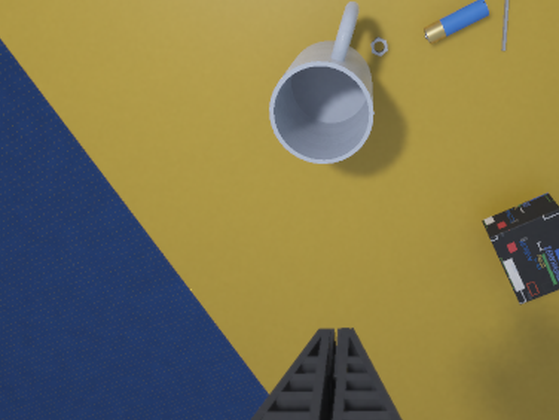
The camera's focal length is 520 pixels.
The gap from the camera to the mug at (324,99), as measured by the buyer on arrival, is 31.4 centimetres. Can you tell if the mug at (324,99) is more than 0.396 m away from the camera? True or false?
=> False.
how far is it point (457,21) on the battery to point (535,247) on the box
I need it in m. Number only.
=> 0.149
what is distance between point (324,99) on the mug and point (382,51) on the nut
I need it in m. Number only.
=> 0.045
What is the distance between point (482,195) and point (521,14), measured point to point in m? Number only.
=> 0.114
